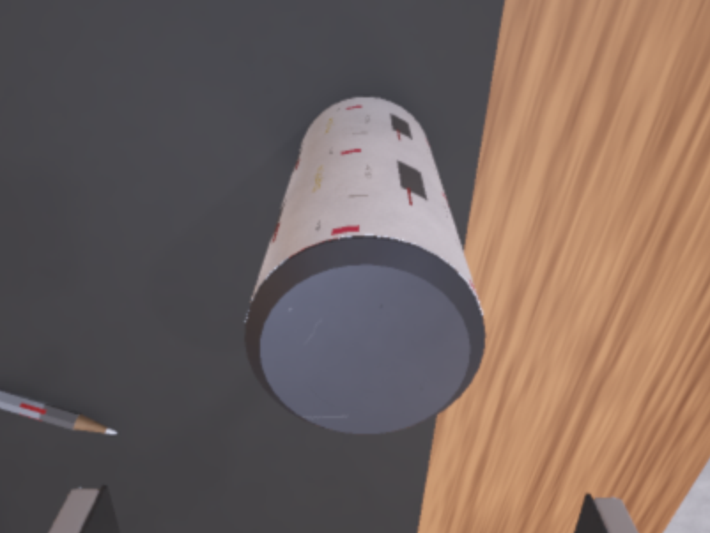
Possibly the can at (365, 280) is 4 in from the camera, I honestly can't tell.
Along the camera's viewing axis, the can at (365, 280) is 5 in out.
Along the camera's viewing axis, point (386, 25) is 9 in out.
